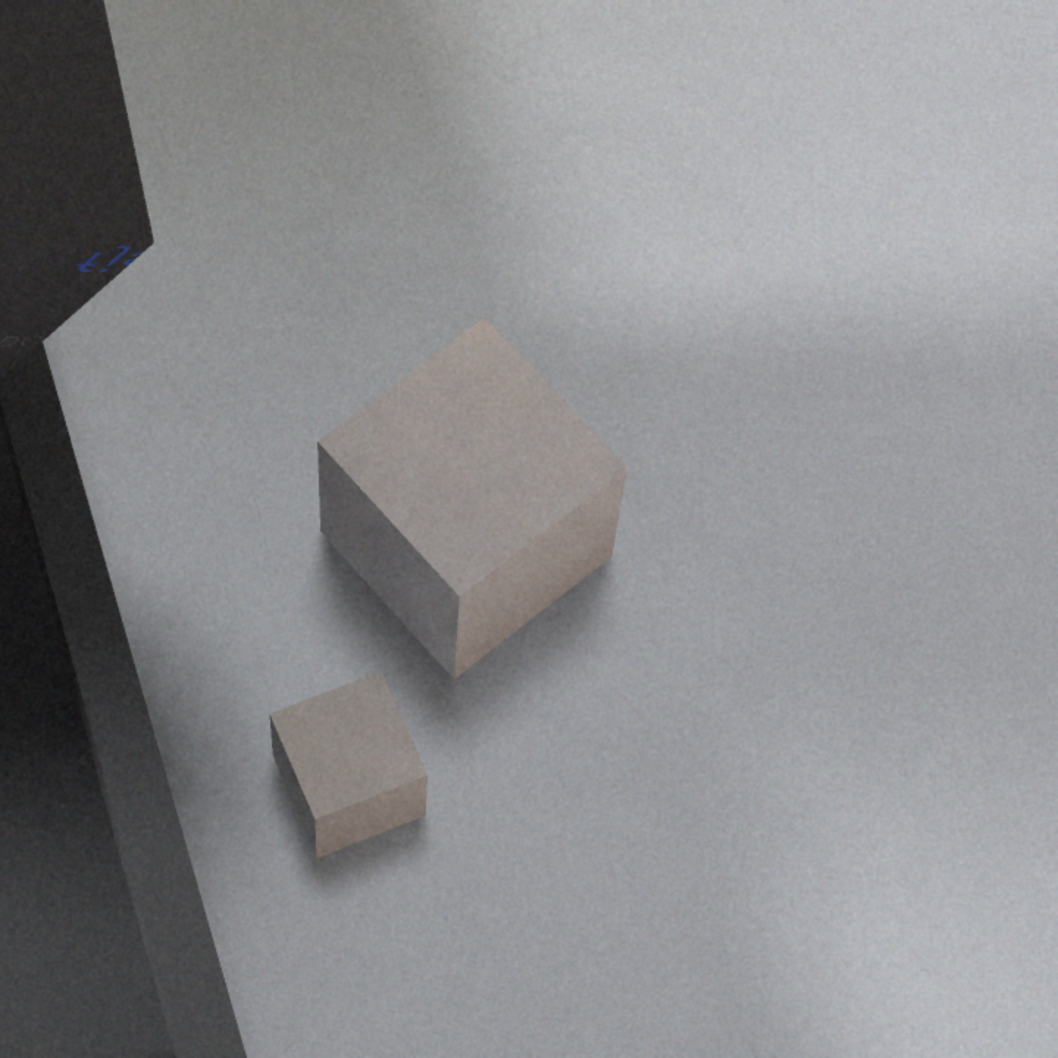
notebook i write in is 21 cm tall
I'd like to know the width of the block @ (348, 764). It measures about 2.9 cm.
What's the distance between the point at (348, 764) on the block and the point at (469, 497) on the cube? My estimate is 6.2 cm.
